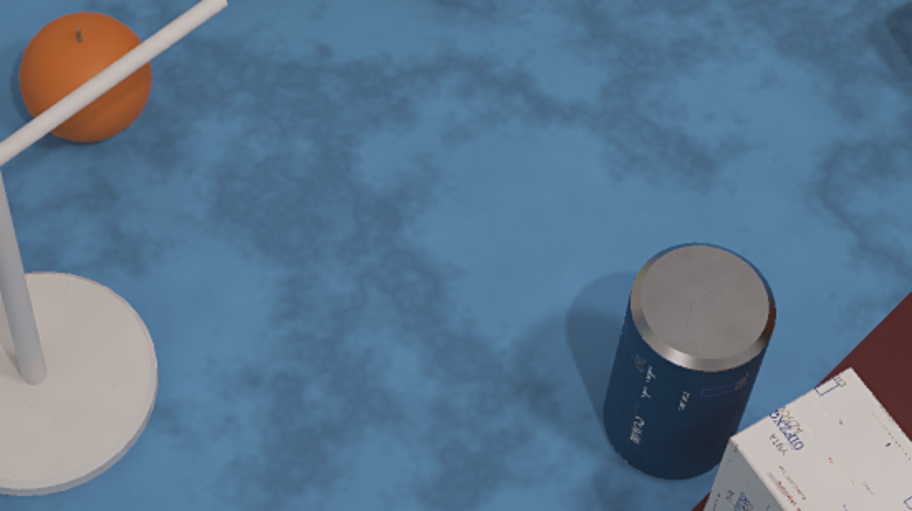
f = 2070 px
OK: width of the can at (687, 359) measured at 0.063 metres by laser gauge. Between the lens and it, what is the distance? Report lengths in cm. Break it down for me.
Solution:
Physical span = 6.3 cm (given)
Endpoints: (619, 339), (753, 383)
Span in pixels = sqrt((753 - 619)^2 + (383 - 339)^2) = 141 px
Depth = focal length * physical span / span in pixels = 2070 * 6.3 / 141 = 92.5 cm
